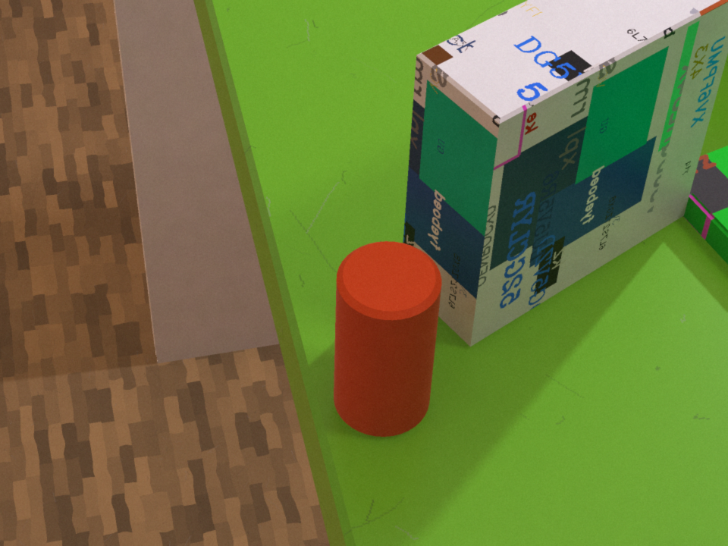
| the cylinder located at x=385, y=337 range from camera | 341mm |
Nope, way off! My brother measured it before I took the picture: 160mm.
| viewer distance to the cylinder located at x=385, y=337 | 160mm |
